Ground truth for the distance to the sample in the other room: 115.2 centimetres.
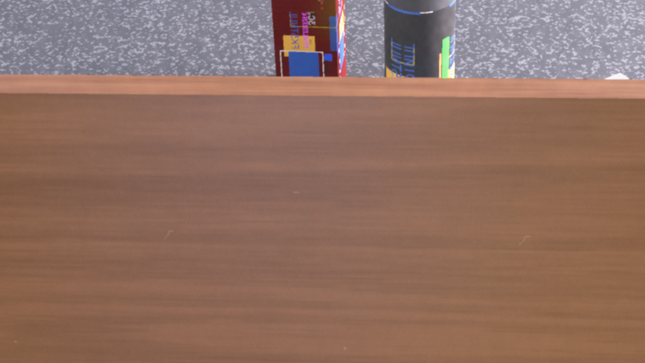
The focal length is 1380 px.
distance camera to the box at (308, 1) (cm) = 147.3
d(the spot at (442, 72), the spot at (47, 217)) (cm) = 71.3
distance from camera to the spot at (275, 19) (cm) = 149.1
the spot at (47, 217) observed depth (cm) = 83.9
